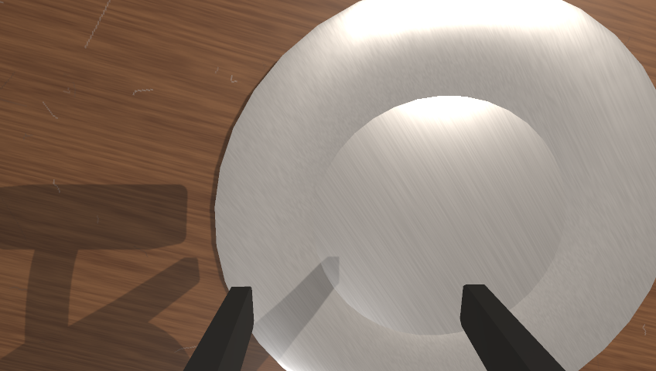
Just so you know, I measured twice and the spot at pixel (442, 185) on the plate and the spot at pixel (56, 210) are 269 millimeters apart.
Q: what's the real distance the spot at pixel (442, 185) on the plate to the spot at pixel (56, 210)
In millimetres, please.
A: 269 millimeters
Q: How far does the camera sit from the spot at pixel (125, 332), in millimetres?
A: 274 millimeters
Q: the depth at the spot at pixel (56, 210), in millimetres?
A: 251 millimeters
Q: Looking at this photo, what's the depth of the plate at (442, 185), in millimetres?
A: 245 millimeters
